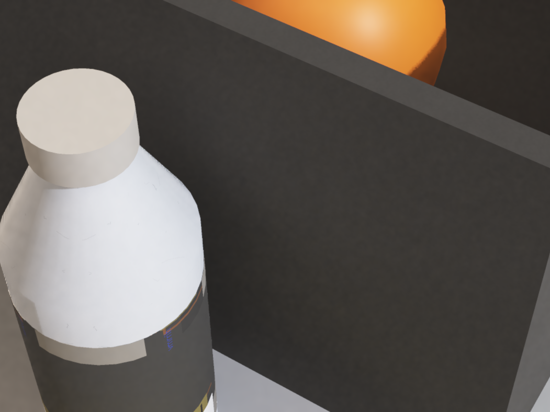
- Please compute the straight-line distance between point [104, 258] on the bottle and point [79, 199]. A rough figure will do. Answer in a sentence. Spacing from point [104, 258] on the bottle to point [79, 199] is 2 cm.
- The stated value is 2 cm.
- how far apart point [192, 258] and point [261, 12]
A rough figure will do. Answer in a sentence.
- It comes to 10 cm.
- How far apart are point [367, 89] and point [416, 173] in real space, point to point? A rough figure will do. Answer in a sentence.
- I get 3 cm.
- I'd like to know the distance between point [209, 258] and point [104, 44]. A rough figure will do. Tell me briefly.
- Straight line: 10 cm.
